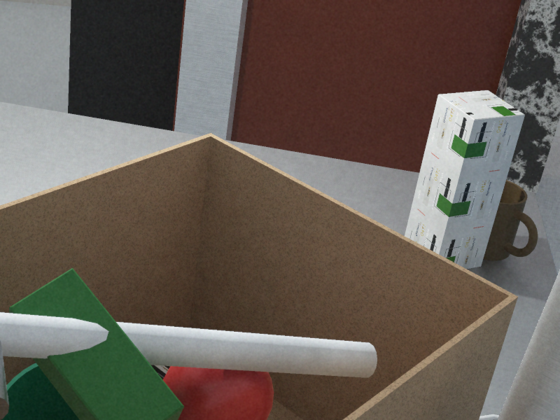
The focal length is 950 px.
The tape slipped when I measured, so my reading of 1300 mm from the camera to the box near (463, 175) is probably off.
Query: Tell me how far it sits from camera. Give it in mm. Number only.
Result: 1019
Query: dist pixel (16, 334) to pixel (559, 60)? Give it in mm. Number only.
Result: 1662
